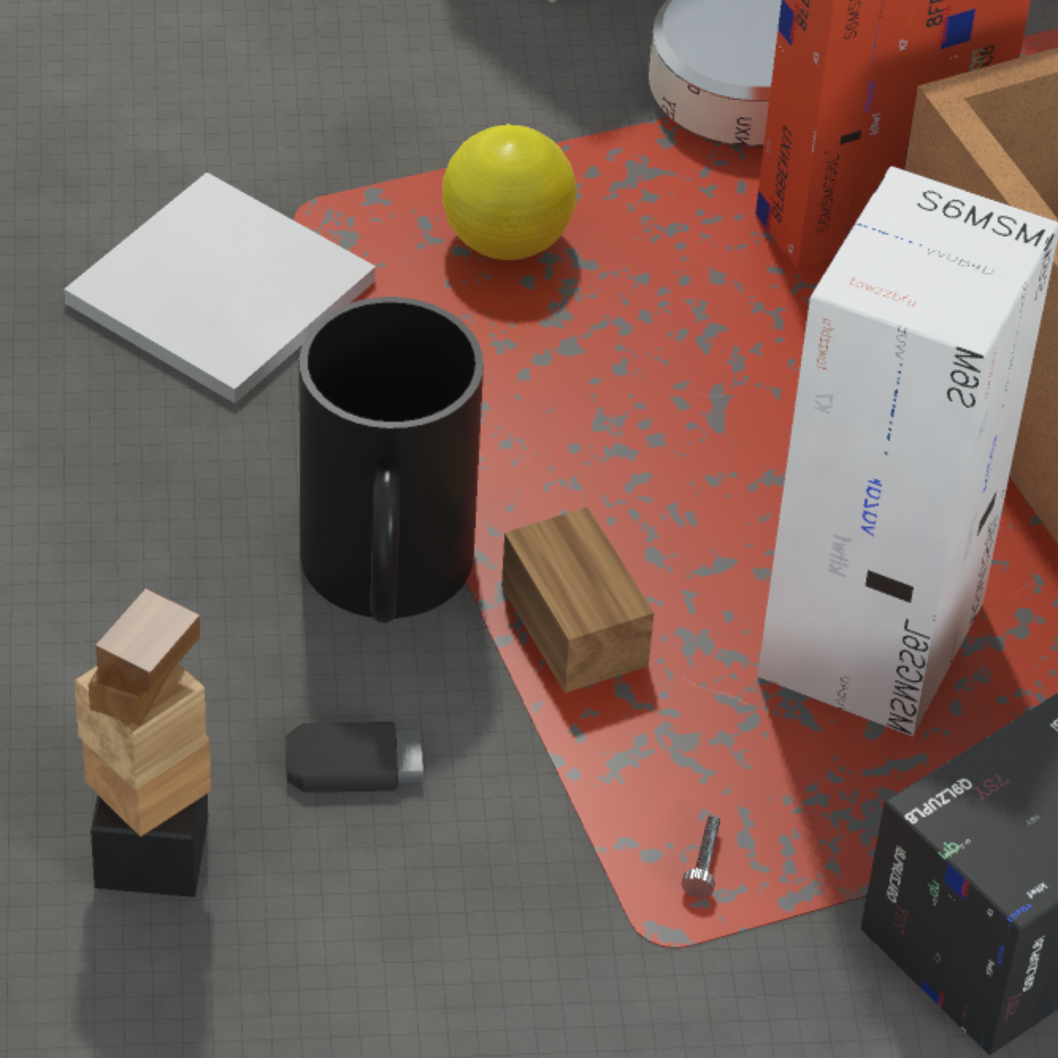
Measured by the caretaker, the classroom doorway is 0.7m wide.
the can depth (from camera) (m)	1.6
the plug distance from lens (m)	1.4
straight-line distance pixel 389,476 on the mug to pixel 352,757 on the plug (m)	0.1
